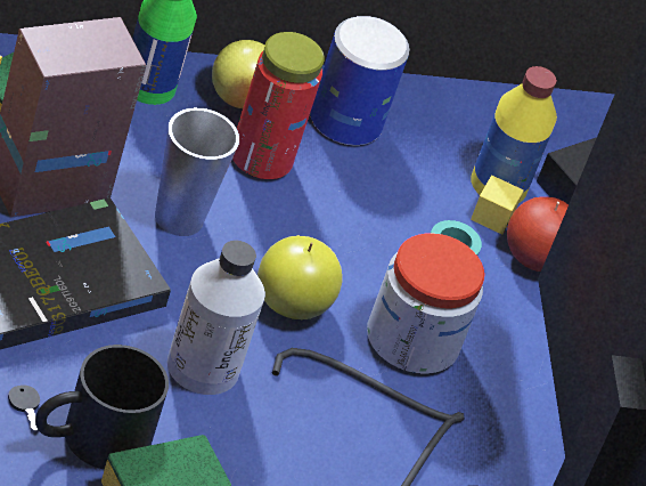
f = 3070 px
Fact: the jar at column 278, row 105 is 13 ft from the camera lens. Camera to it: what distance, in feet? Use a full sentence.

Along the camera's viewing axis, the jar at column 278, row 105 is 13 ft out.

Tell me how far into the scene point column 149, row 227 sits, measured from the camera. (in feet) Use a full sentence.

Measured from the camera, point column 149, row 227 is 13 ft away.

